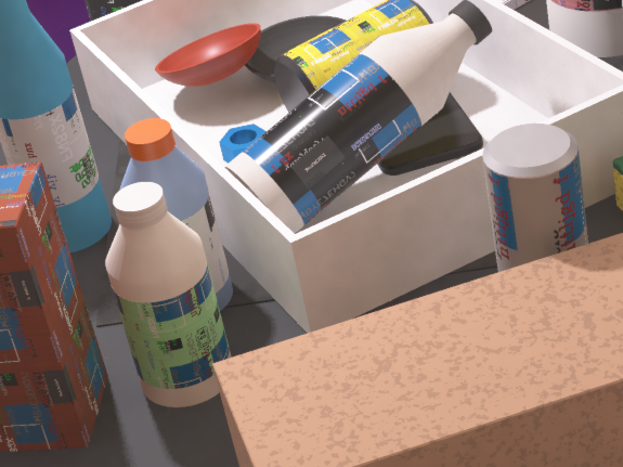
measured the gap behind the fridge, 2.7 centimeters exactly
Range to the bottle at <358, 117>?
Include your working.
Physical size ~ 6.4 cm
Edge pixels: (338, 71), (399, 143)
Size in pixels = sqrt((399 - 338)**2 + (143 - 71)**2) = 94 px
Focal length ~ 1610 px
Distance from the camera = focal length * physical size / size in pixels = 1610 * 6.4 / 94 = 109.6 cm
